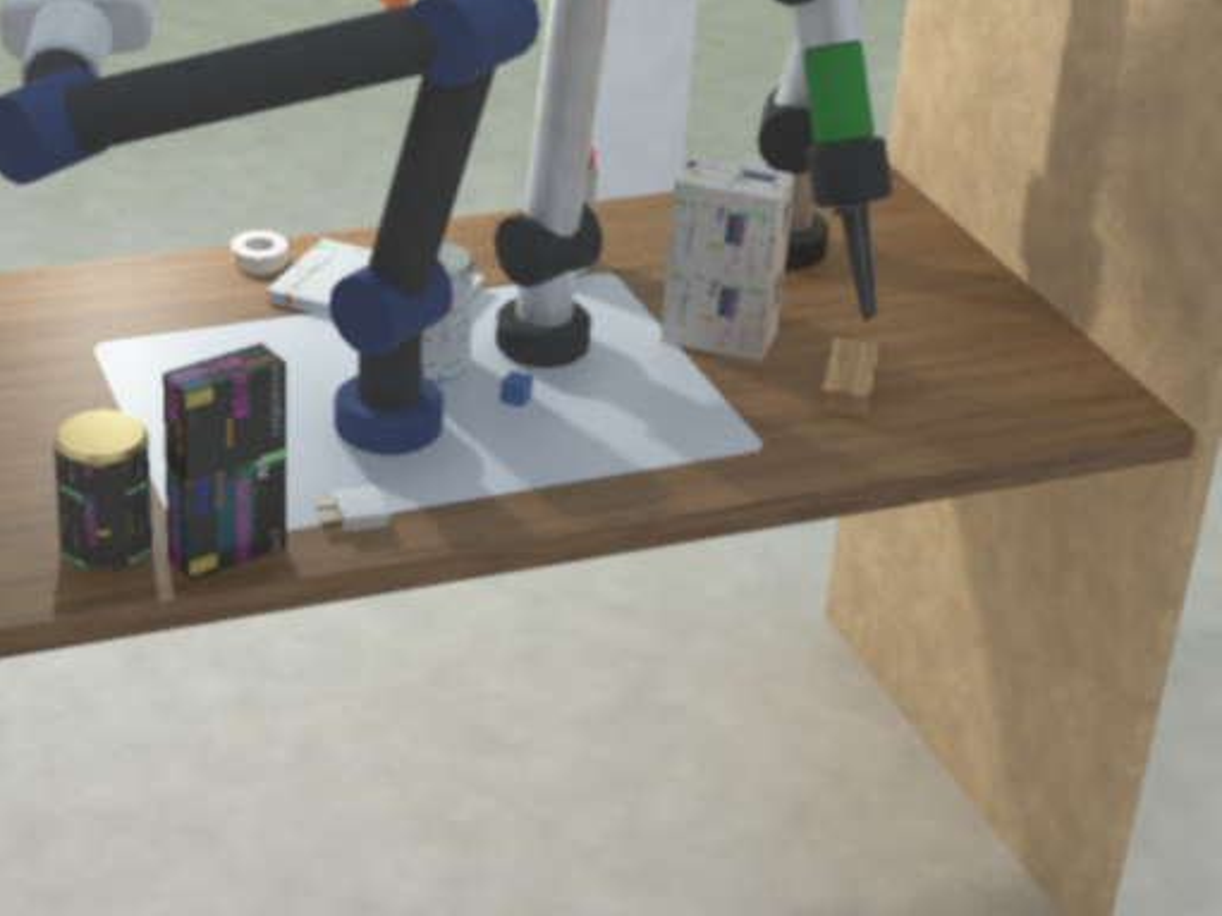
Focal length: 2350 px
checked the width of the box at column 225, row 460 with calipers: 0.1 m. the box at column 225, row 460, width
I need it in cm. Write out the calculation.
Real span = 10.0 cm (as stated)
So the width is 10.0 cm.
